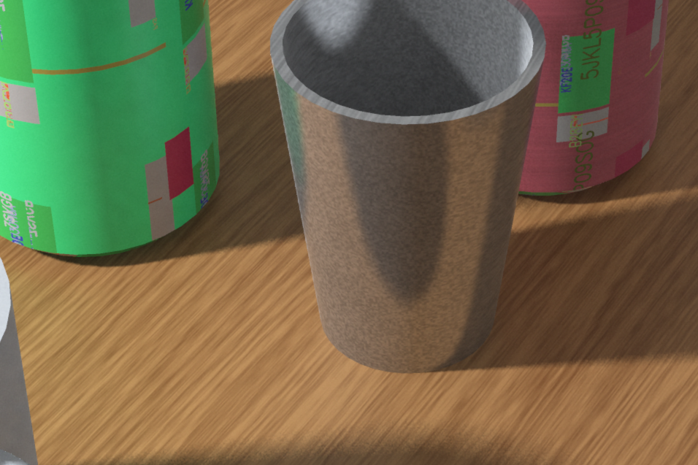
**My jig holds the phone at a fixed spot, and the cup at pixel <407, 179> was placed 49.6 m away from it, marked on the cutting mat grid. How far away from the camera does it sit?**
That 49.6 m doesn't fit this picture. I'd estimate 49.6 cm.

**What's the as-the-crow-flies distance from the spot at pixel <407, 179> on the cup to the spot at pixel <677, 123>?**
15.5 cm.

